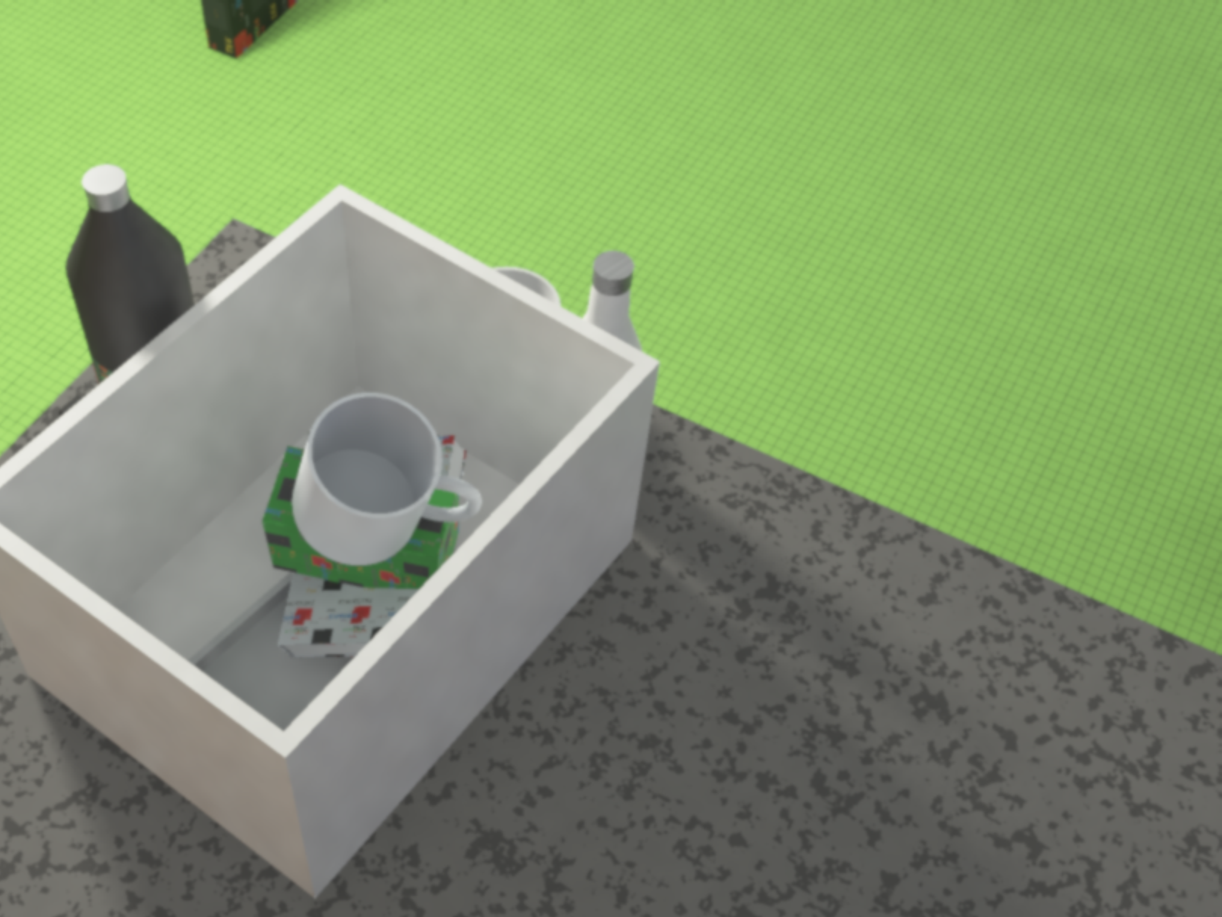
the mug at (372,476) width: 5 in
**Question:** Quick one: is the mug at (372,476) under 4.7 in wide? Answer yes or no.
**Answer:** No.

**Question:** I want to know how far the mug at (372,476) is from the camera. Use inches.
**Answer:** 48.1

